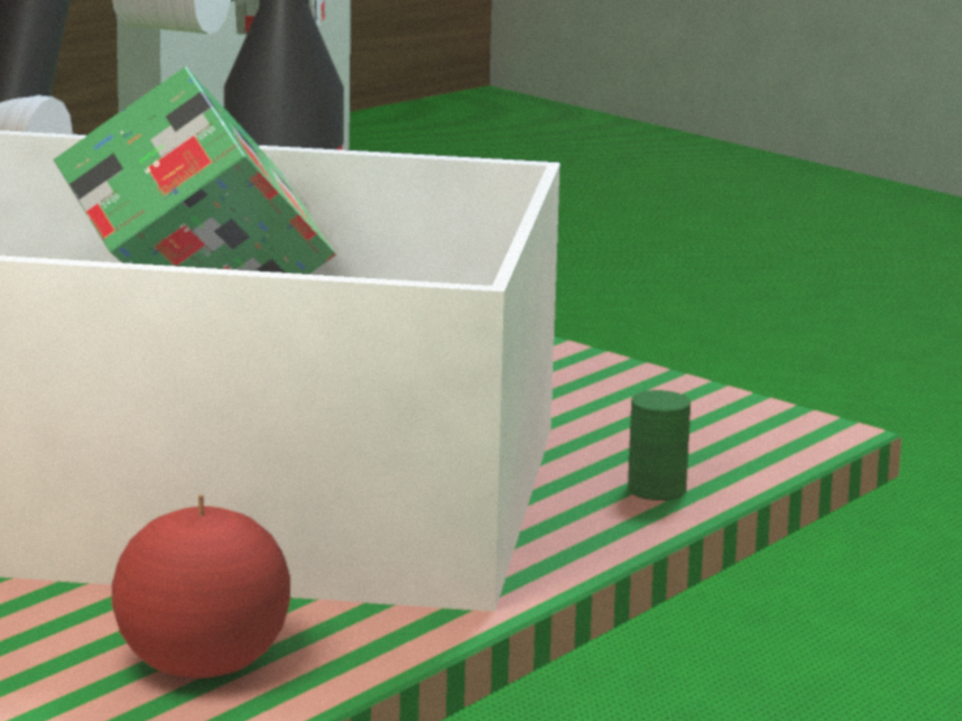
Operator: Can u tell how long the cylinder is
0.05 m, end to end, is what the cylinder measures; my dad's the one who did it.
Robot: 0.05 m end to end.
